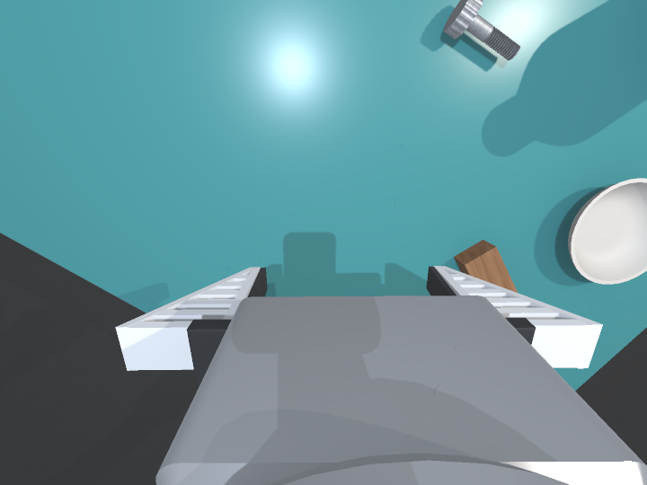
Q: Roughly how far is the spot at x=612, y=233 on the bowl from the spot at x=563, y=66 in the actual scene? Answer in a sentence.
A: I'd say 140 mm.
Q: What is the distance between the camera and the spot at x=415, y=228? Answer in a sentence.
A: The depth is 252 mm.
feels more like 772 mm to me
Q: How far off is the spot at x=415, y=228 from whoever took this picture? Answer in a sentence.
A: The camera is 252 mm from the spot at x=415, y=228.
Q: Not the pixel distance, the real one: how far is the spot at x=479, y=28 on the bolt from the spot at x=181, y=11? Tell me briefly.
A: About 187 mm apart.
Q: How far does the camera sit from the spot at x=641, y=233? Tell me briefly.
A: 258 mm.
